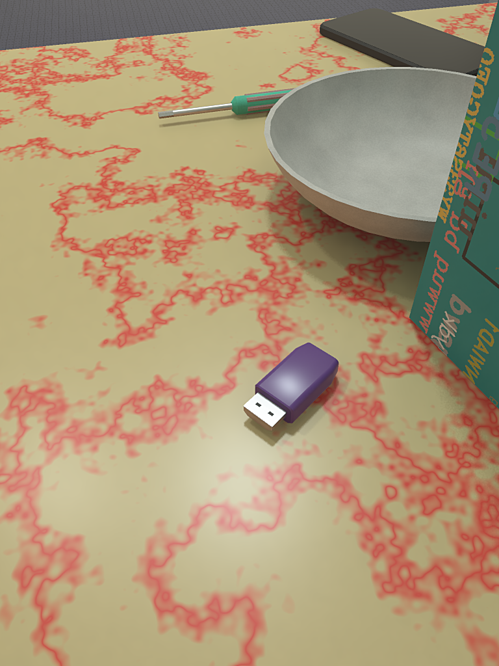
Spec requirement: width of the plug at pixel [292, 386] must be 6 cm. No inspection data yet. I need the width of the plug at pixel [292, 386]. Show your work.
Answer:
Depth ≈ 21.3 cm
Opposite edges: (273, 368), (309, 405)
Apparent span = √((309 - 273)² + (405 - 368)²) = 52 px
Focal length ≈ 550 px
Actual span = depth × apparent span / focal length = 21.3 × 52 / 550 = 2.0 cm
